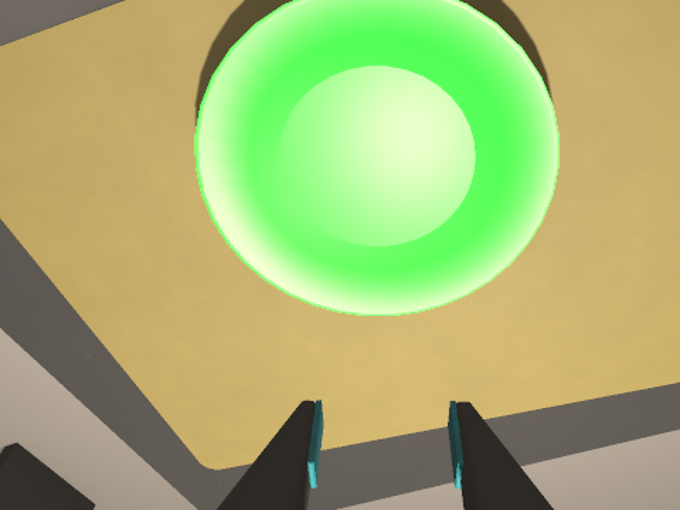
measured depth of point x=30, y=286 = 43.1 centimetres
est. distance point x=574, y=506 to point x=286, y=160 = 185.5 centimetres
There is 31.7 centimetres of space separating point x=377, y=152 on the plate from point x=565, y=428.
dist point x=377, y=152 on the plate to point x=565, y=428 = 31.7 centimetres
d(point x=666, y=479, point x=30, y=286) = 185.4 centimetres
